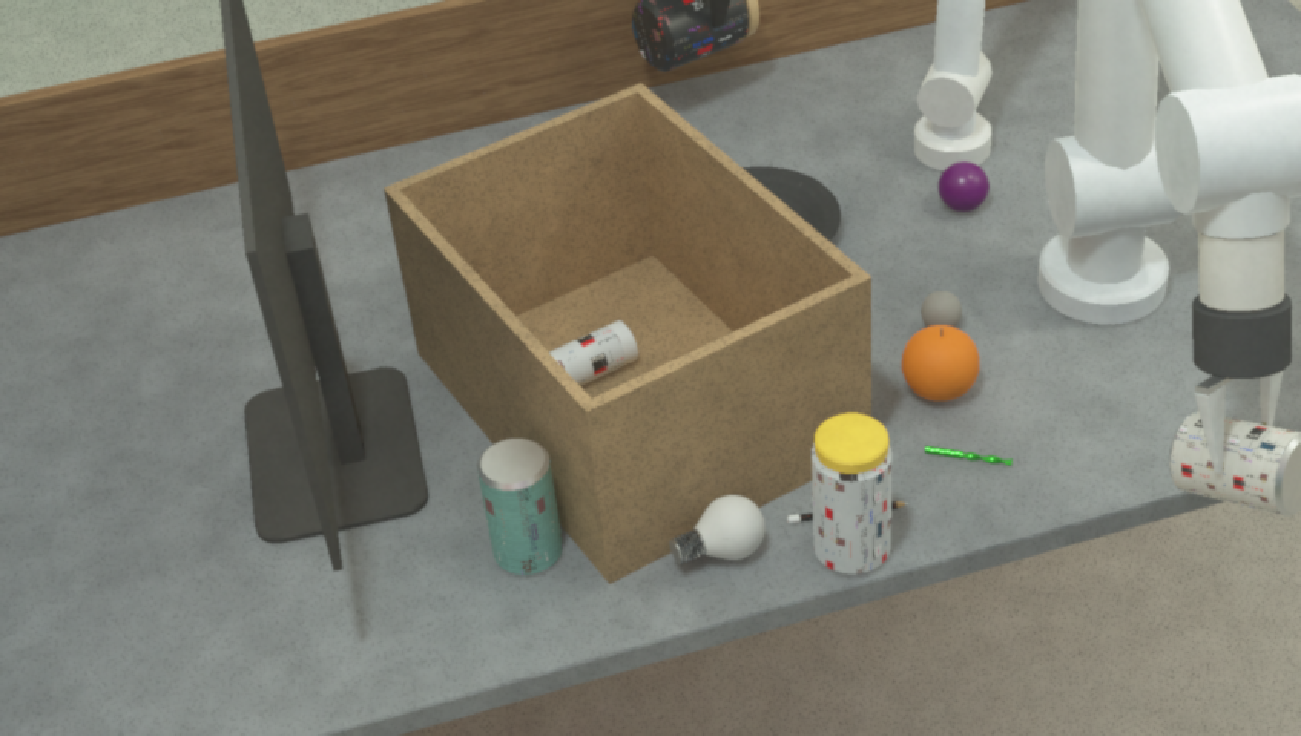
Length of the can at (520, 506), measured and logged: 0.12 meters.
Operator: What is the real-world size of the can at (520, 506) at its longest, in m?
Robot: 0.12
